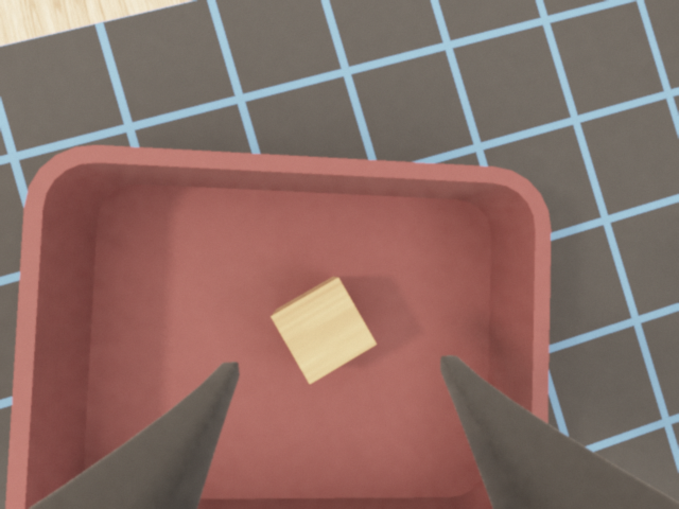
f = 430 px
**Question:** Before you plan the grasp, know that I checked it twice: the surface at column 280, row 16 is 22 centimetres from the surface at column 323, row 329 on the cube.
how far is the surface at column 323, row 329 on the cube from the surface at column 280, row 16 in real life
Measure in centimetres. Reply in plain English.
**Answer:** 22 centimetres, going by the figure you gave.

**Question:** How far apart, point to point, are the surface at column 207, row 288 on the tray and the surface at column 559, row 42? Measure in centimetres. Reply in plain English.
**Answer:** Straight line: 31.1 centimetres.

